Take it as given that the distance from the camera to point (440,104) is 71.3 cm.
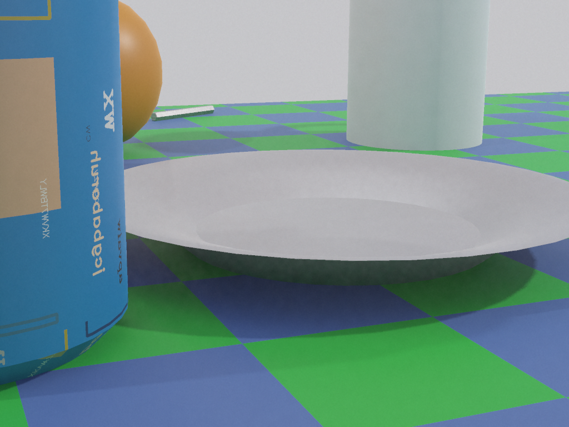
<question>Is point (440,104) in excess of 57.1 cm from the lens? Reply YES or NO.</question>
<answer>YES</answer>
